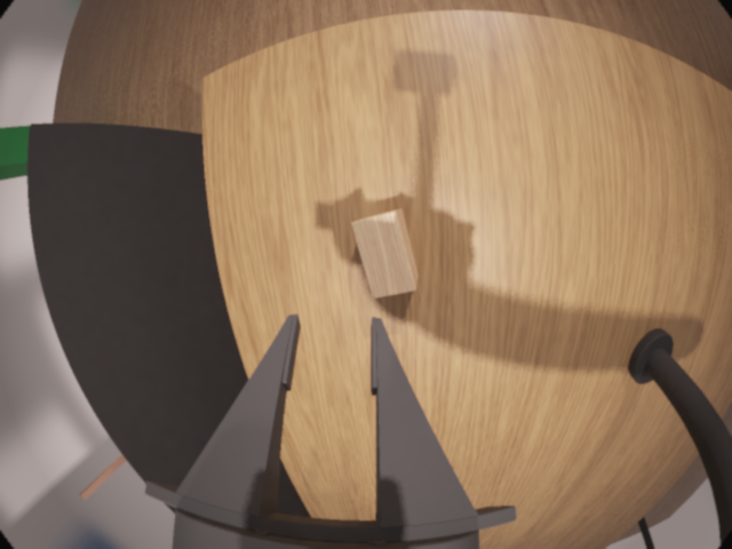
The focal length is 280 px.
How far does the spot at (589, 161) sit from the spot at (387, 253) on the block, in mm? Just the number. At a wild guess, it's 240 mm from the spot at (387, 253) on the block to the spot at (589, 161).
259
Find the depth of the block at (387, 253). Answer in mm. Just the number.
256
